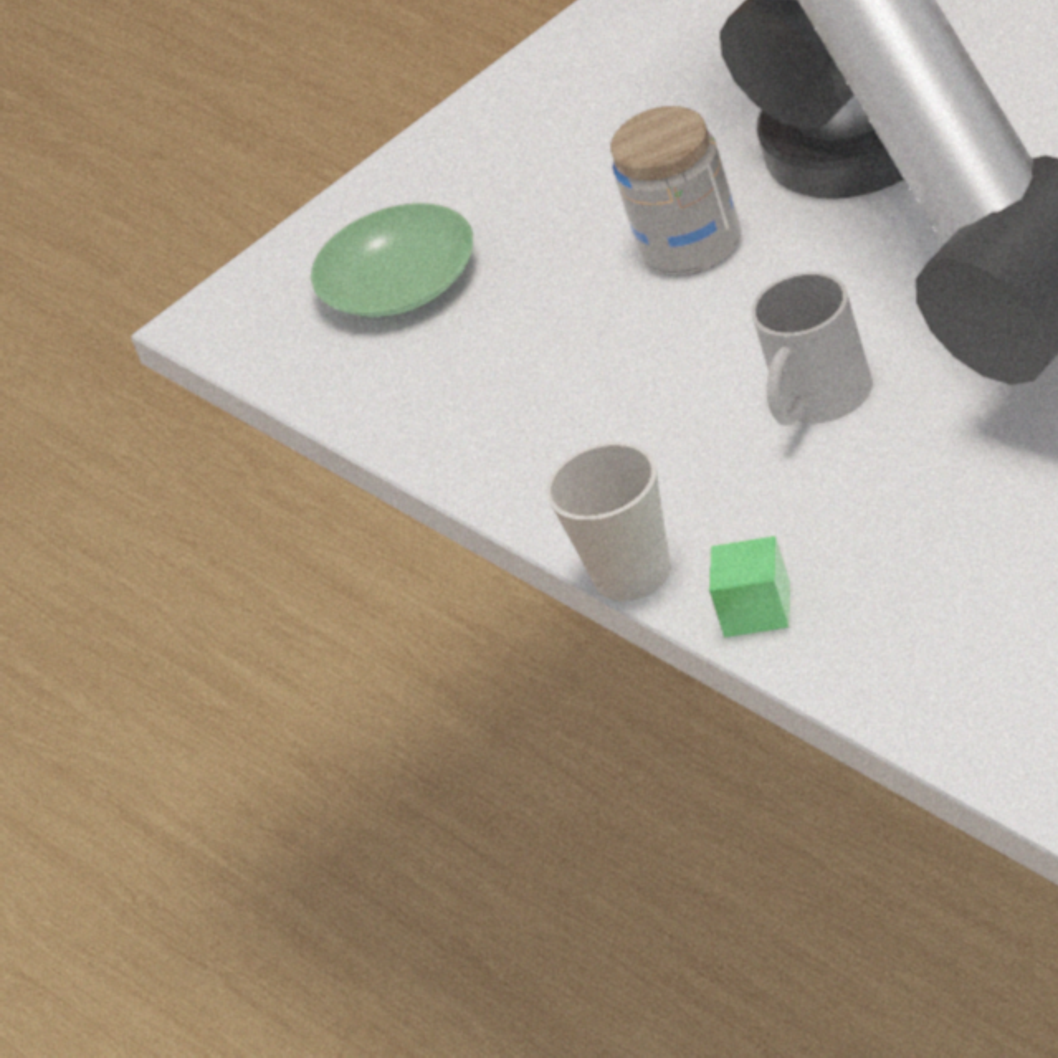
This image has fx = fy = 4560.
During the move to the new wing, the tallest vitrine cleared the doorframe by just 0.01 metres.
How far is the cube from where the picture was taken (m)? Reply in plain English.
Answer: The cube sits about 2.94 metres away.
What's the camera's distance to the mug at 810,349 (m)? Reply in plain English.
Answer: I'd estimate 3.08 metres.
